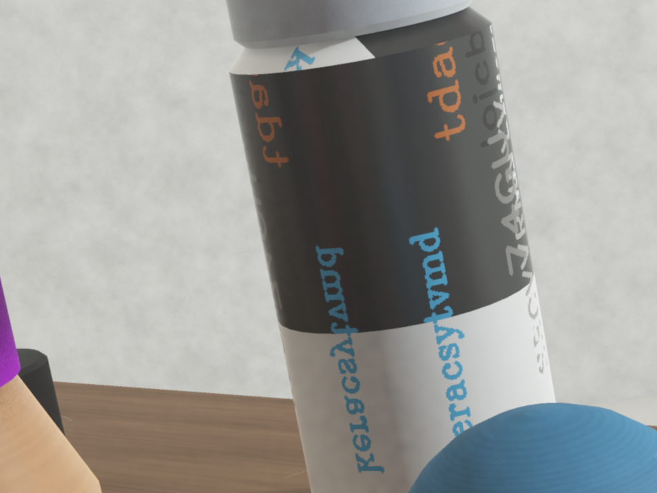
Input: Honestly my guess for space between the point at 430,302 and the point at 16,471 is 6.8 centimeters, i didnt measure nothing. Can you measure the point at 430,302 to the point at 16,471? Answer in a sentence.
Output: The distance is about 19.5 centimeters.
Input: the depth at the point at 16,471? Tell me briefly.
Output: Somewhere near 24.1 centimeters.
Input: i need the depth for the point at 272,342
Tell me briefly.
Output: Somewhere near 355.4 centimeters.
